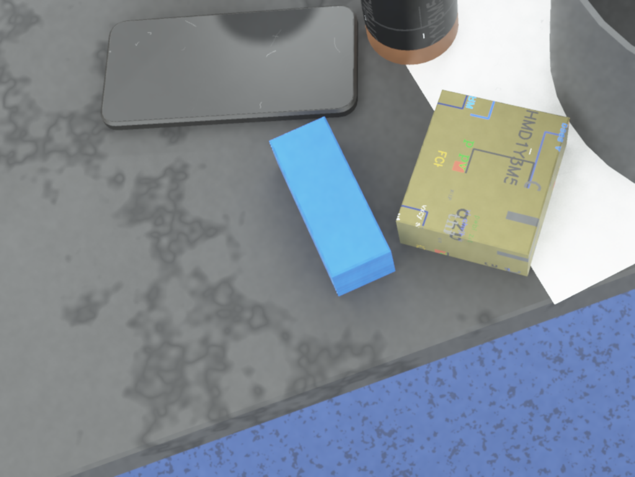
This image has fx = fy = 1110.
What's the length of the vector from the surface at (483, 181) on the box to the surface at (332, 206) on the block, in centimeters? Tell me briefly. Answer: 7.8 centimeters or so.
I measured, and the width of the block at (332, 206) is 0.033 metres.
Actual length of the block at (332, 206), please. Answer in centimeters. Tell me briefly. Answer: It's 9 centimeters long.
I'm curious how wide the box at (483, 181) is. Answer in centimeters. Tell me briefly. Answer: 6.9 centimeters
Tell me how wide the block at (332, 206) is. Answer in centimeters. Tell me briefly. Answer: From what you told me, 3.3 centimeters.
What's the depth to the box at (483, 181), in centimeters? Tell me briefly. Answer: The camera is 56.1 centimeters from the box at (483, 181).
